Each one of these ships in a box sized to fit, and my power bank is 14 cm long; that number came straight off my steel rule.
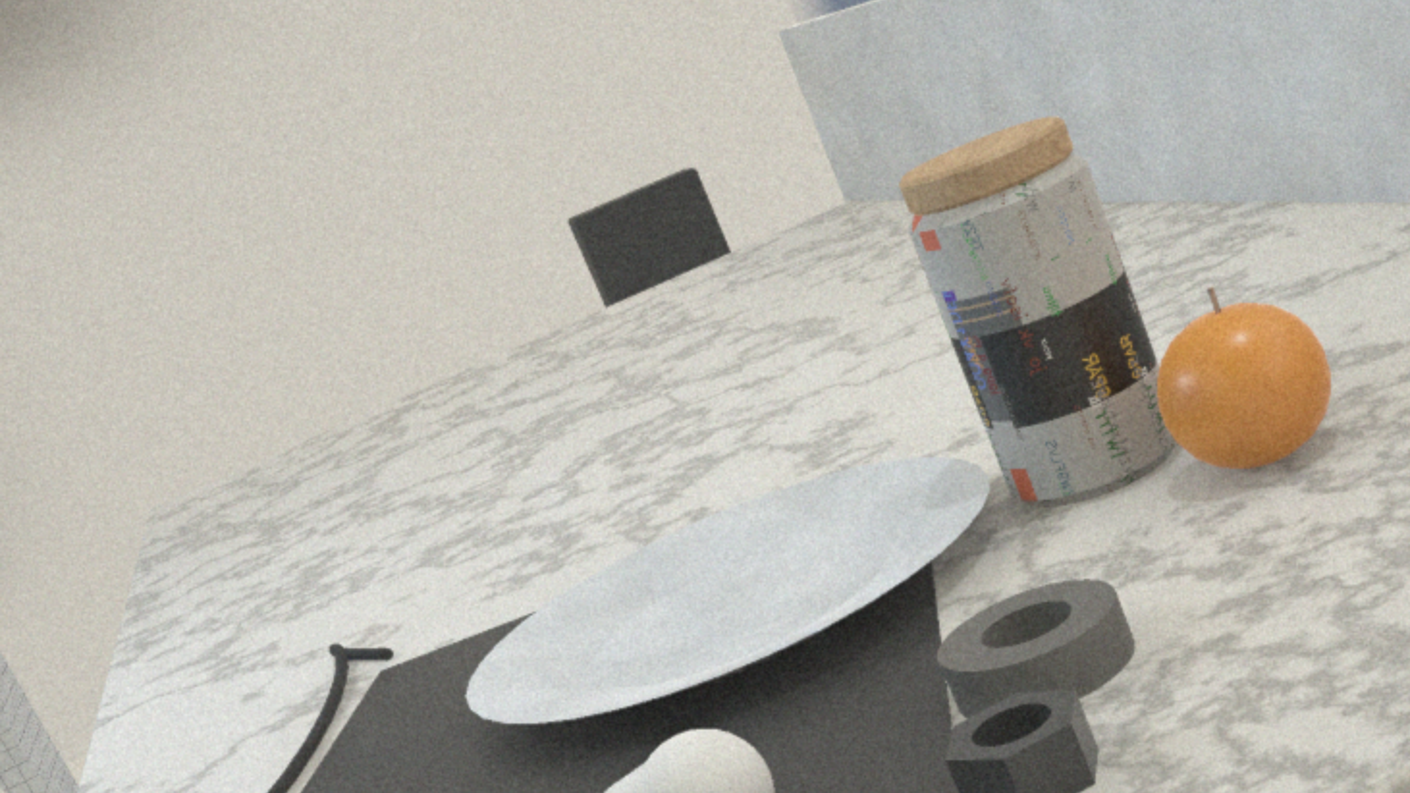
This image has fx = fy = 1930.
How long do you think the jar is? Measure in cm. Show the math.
Distance from the camera ≈ 77.7 cm
Opposite edges: (978, 140), (1102, 493)
Apparent size = √((1102 - 978)² + (493 - 140)²) = 374 px
Physical size = distance from the camera · apparent size / focal length = 77.7 · 374 / 1930 = 15.1 cm
